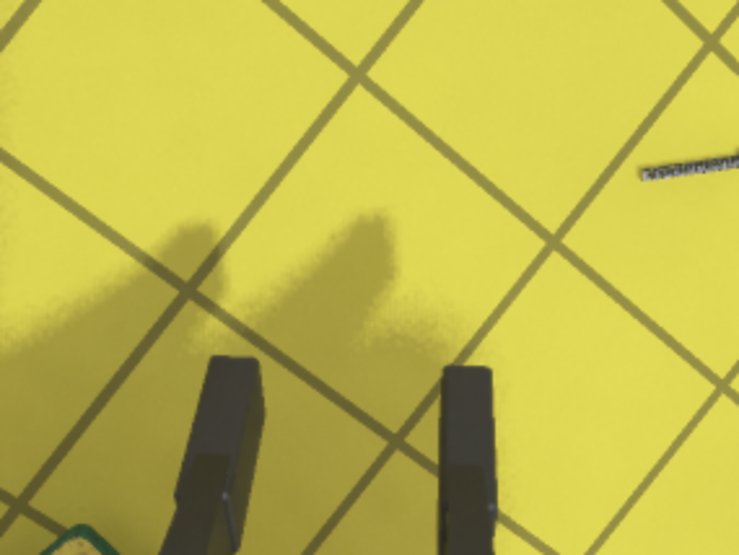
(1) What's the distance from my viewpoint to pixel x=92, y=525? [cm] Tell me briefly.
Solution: Depth: 19.9cm.
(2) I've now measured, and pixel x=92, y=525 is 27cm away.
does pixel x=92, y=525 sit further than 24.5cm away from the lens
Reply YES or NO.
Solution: YES
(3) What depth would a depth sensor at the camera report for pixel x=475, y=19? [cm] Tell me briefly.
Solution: 26.5cm.
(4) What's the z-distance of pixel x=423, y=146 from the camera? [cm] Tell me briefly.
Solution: Depth: 26.9cm.
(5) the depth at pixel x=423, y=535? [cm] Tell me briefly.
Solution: 28.8cm.
